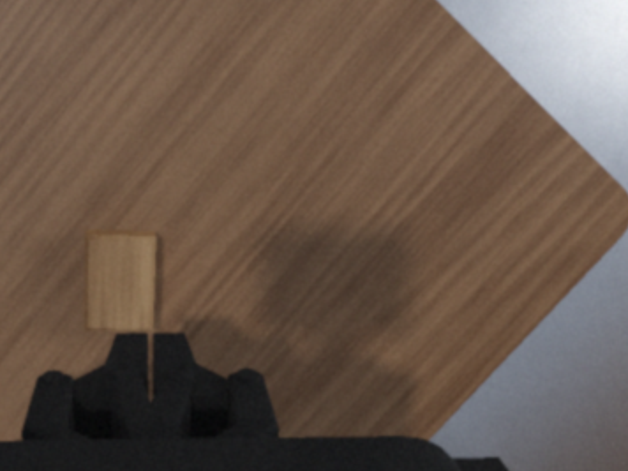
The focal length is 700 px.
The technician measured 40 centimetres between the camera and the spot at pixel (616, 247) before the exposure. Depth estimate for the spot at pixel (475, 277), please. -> 38.1 centimetres
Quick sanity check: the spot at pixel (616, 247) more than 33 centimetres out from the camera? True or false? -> true
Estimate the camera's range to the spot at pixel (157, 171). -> 32.7 centimetres
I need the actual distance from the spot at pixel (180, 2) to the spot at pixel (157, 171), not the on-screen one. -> 7.7 centimetres
